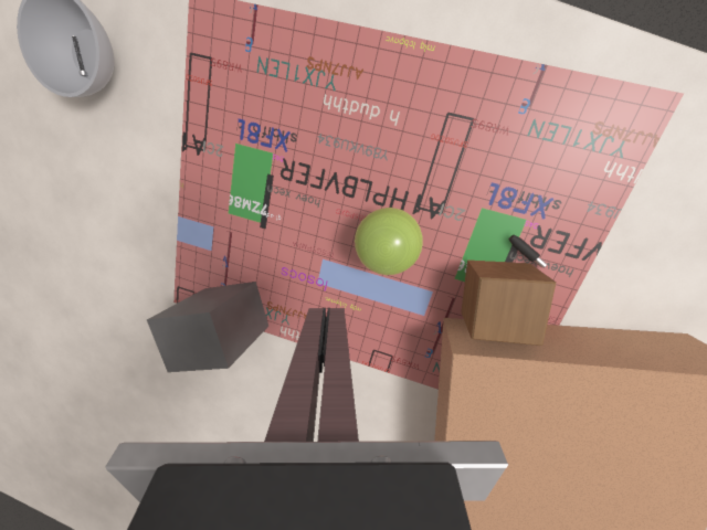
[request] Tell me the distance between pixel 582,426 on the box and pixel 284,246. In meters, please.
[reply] Straight line: 0.294 m.
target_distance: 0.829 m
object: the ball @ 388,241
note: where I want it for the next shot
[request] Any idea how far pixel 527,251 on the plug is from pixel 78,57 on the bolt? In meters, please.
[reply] About 0.444 m, straight-line.
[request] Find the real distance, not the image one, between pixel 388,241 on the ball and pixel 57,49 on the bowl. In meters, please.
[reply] Estimated: 0.358 m.
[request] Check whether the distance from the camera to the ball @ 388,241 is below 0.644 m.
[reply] yes
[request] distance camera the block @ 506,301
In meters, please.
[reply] About 0.221 m.
